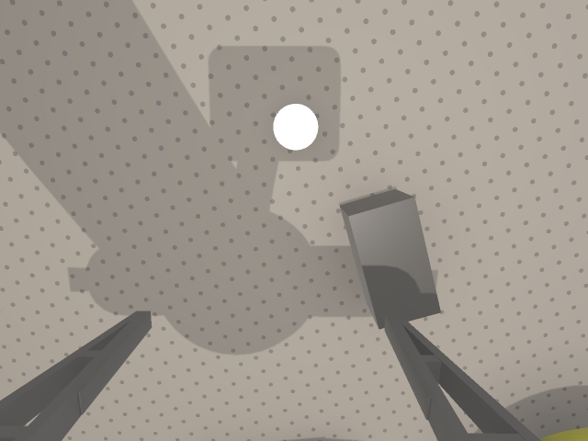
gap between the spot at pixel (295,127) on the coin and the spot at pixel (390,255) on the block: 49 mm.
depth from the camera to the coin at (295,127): 110 mm
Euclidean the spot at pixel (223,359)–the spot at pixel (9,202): 90 mm
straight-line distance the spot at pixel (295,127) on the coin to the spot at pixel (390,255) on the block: 49 mm
